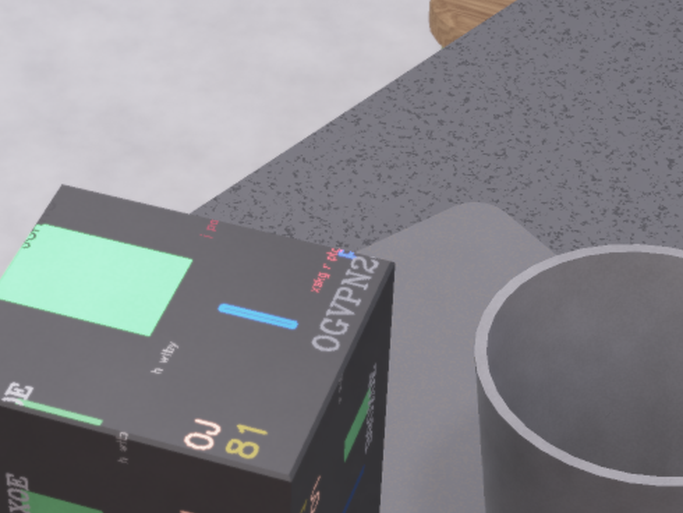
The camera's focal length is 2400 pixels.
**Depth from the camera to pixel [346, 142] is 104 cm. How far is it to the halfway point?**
It works out to 52 cm.

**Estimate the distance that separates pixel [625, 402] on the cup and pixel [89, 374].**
I get 29 cm.

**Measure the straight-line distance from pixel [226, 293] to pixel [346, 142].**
Straight line: 45 cm.

